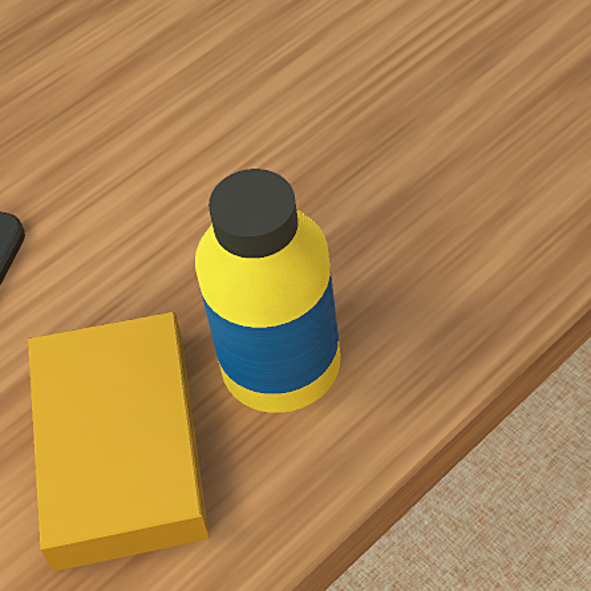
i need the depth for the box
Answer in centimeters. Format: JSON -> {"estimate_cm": 53.7}
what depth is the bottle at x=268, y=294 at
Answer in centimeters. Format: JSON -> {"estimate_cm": 50.9}
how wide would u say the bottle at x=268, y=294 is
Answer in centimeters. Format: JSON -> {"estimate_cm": 4.6}
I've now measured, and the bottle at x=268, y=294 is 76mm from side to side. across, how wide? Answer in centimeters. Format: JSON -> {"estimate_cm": 7.6}
